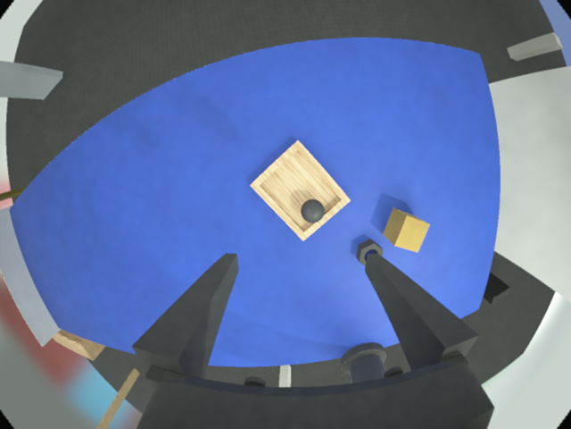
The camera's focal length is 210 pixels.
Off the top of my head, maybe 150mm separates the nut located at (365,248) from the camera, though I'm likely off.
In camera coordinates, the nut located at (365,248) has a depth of 262mm.
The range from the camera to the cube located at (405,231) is 231mm.
